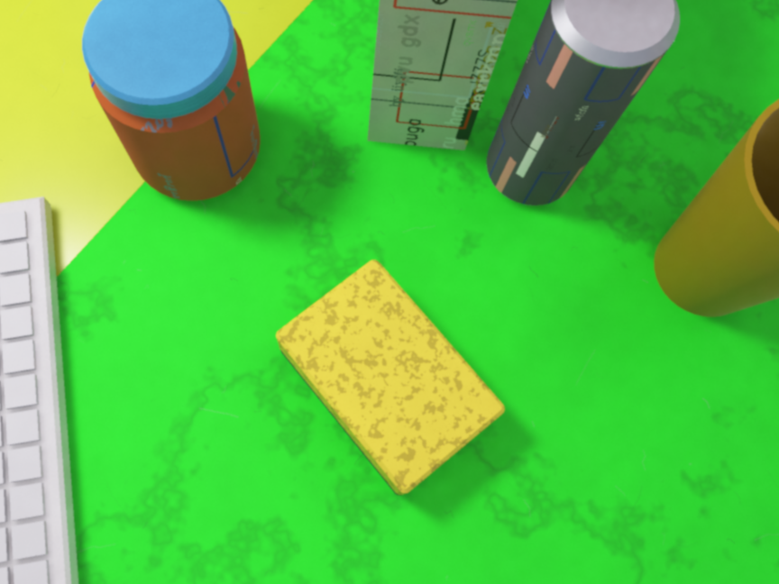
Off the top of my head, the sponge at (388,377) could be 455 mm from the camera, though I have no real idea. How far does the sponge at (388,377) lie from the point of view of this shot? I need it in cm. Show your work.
True size ≈ 10.3 cm
Endpoints: (322, 297), (453, 453)
Size in the image = √((453 − 322)² + (453 − 297)²) = 204 px
Focal length ≈ 690 px
Depth = focal length × true size ÷ size in the image = 690 × 10.3 ÷ 204 = 34.8 cm
